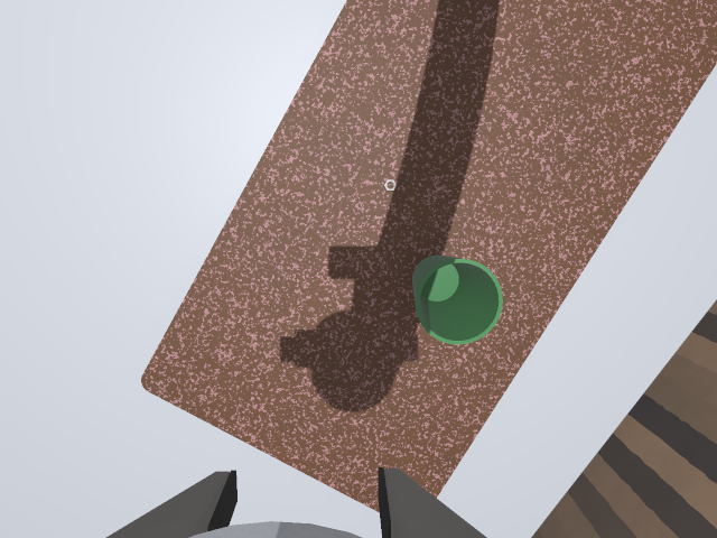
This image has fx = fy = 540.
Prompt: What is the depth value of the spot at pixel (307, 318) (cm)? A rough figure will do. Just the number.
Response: 50

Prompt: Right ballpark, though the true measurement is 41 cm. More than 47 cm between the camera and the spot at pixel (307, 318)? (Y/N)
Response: N

